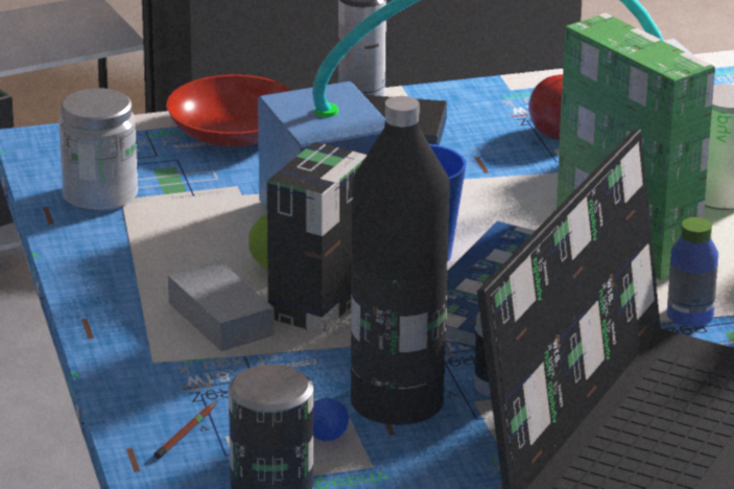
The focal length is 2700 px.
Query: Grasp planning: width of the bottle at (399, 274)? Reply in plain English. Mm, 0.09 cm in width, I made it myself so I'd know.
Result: 0.09 cm can't be right. It looks like about 0.09 m.
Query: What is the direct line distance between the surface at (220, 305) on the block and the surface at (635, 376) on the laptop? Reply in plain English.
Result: Looks like 0.41 m.
